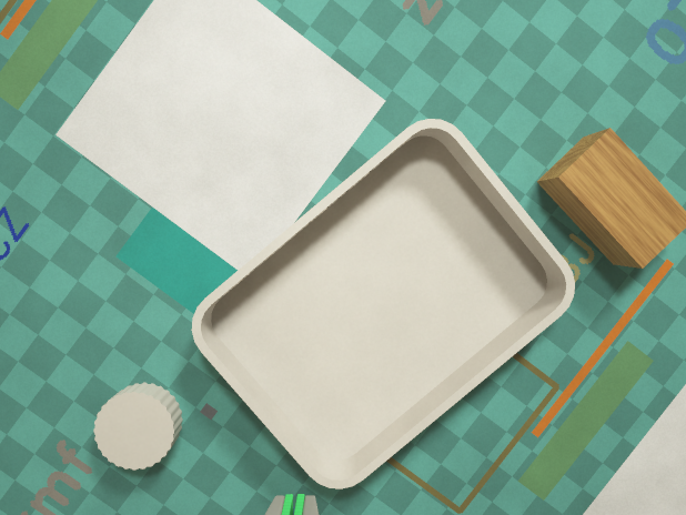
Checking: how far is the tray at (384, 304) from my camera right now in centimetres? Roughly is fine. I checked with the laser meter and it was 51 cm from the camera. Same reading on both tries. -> 51
